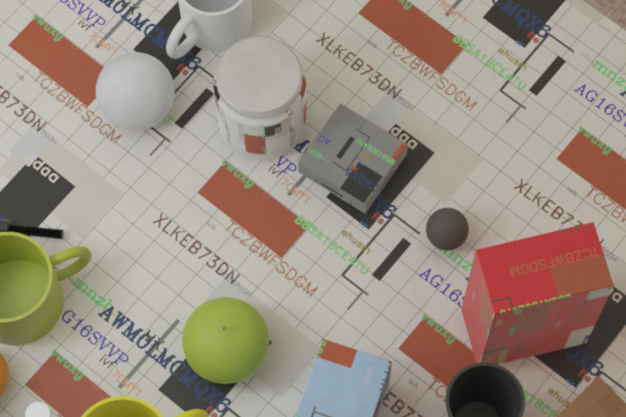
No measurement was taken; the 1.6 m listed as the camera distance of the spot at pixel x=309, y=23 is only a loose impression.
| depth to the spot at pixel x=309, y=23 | 1.83 m |
